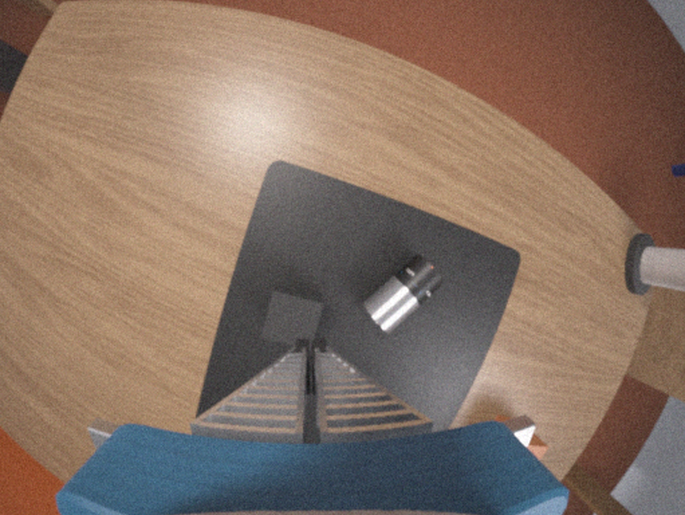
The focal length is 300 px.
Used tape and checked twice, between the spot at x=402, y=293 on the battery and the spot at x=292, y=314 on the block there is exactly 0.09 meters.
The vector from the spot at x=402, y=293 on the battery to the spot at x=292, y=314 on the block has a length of 0.09 meters.
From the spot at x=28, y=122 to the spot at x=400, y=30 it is 1.52 meters.
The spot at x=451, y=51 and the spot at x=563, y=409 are 1.55 meters apart.
